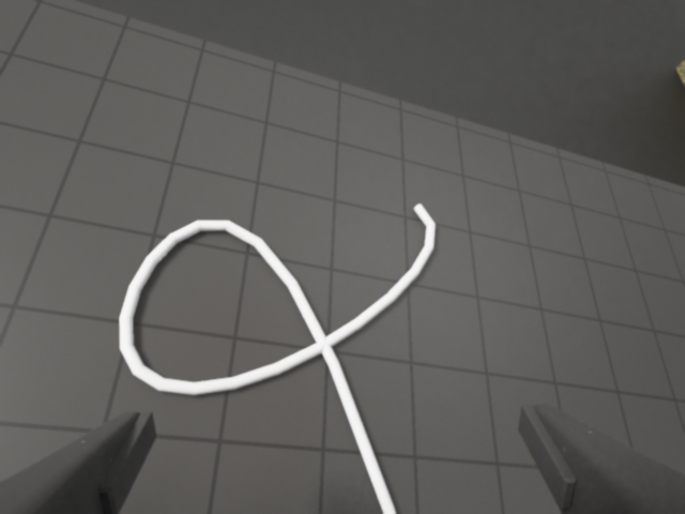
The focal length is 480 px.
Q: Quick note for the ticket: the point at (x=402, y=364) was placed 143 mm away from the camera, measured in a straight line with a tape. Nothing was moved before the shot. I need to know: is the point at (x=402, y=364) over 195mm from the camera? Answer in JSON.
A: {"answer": false}
